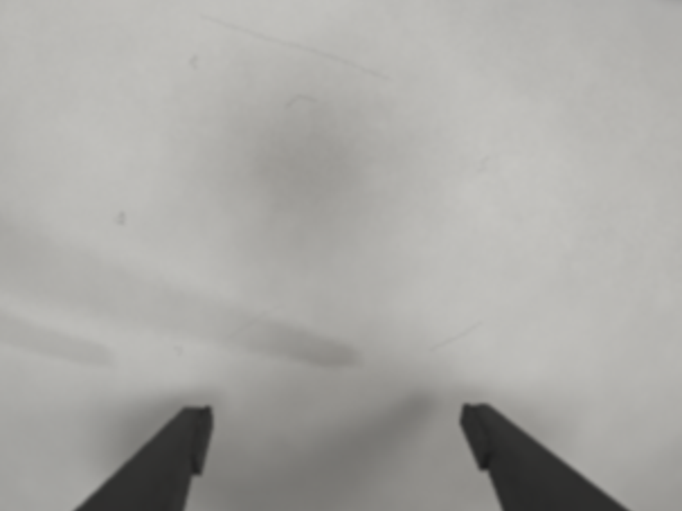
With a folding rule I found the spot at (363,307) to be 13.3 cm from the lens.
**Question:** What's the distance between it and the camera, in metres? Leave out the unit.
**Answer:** 0.133

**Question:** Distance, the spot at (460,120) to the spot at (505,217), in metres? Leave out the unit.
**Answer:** 0.027

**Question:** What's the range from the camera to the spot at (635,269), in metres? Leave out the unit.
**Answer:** 0.139

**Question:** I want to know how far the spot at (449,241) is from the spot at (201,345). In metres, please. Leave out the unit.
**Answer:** 0.068

